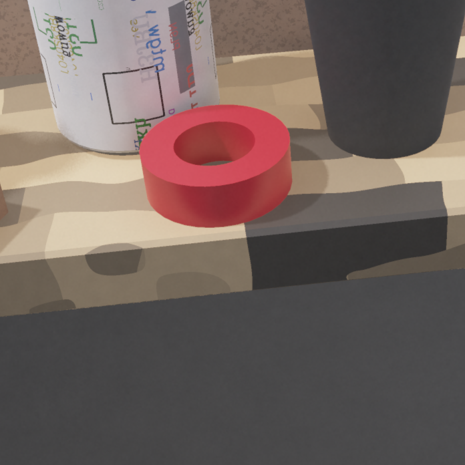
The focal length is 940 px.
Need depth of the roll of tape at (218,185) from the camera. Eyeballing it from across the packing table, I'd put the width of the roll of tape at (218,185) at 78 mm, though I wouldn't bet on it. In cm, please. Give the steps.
Physical span ≈ 5.6 cm
Opposite edges: (143, 178), (290, 154)
Apparent span = √((290 − 143)² + (178 − 154)²) = 149 px
Distance from the camera = focal length × physical span ÷ apparent span = 940 × 5.6 ÷ 149 = 35.3 cm
